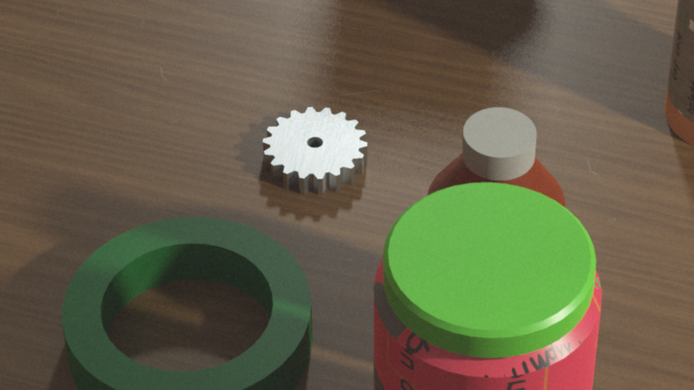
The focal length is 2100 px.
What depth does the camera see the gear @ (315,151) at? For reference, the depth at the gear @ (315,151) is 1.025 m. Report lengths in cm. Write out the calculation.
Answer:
Distance ~ 102.5 cm (given)
There's nothing to calculate: the depth is 102.5 cm.
